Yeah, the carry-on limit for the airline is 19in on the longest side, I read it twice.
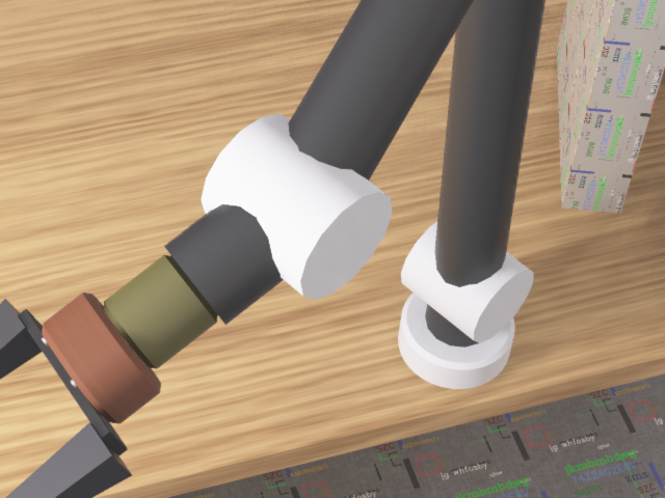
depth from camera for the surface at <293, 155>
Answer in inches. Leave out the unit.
34.9
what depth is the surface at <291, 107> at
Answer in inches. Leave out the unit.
60.5
